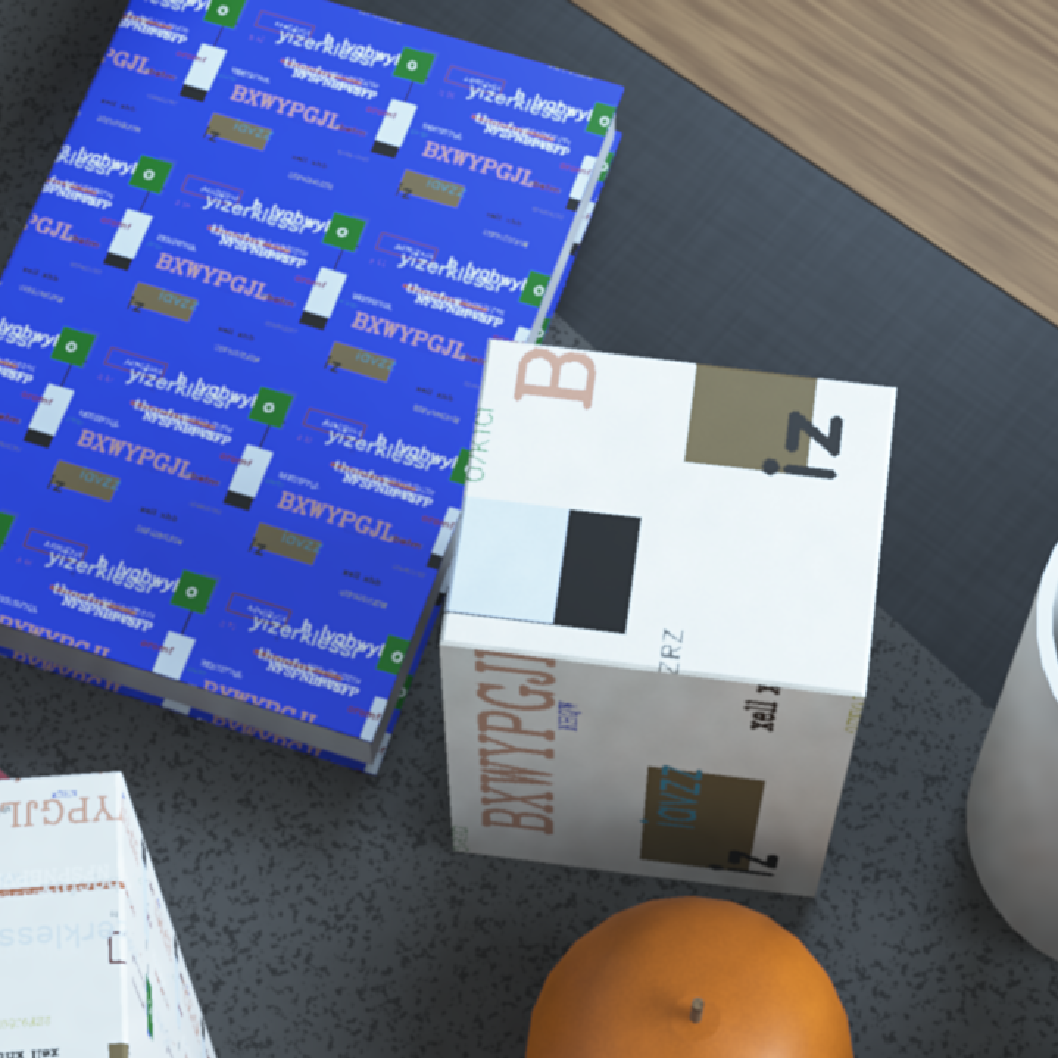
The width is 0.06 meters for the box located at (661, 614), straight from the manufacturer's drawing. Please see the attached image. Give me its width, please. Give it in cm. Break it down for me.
True size ~ 6.0 cm (from the question)
Answer: 6.0 cm
